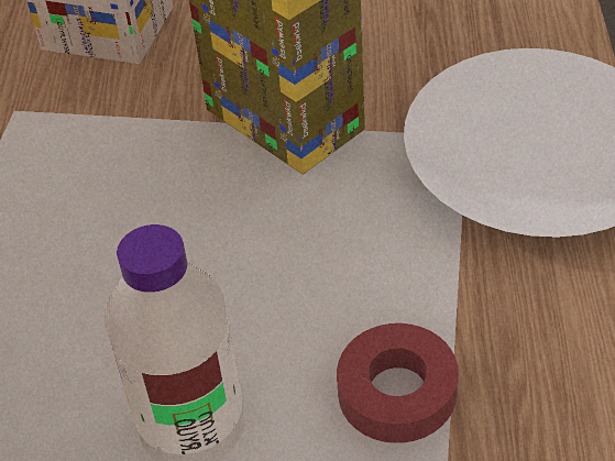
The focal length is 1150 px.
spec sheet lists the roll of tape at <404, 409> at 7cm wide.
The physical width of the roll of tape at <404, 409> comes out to 7cm.
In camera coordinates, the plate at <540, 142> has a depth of 84cm.
